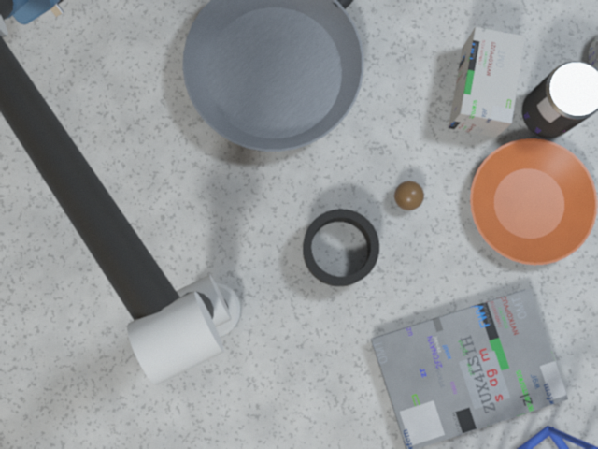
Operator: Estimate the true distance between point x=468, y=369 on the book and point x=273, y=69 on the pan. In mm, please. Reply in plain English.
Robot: Measured point to point, point x=468, y=369 on the book and point x=273, y=69 on the pan are 478 mm apart.
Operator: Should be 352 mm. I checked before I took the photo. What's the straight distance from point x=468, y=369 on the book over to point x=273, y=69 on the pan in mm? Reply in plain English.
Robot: The distance from point x=468, y=369 on the book to point x=273, y=69 on the pan is 352 mm.
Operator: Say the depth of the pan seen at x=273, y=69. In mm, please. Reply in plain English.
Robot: Along the camera's viewing axis, the pan seen at x=273, y=69 is 766 mm out.
